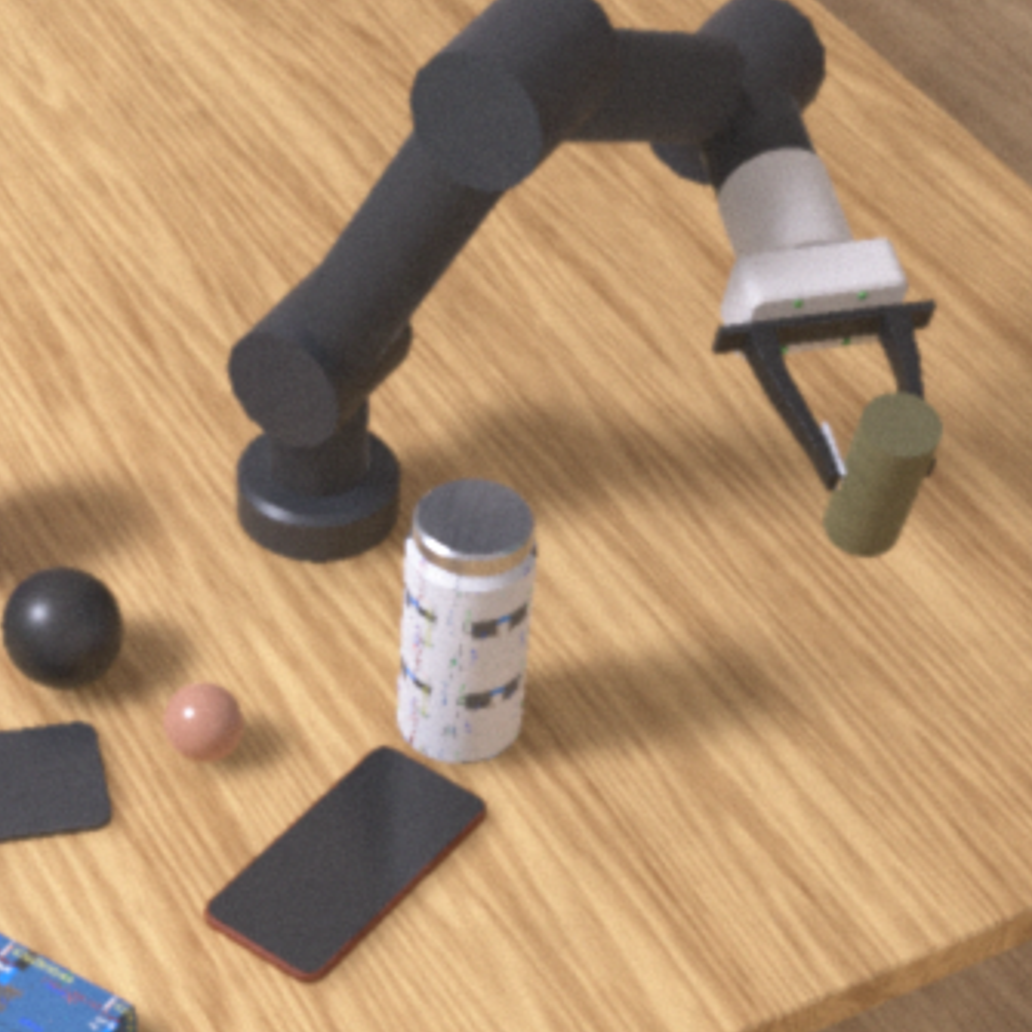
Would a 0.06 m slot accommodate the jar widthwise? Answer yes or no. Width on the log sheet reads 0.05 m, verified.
yes
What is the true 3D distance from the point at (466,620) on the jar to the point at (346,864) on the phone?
roughly 0.11 m
